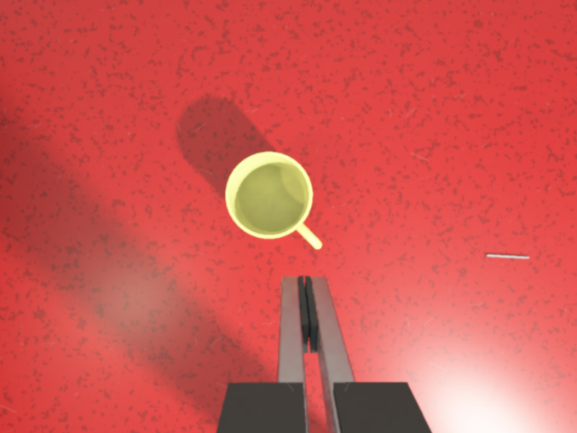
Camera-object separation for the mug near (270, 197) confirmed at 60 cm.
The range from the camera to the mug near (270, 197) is 60 cm.
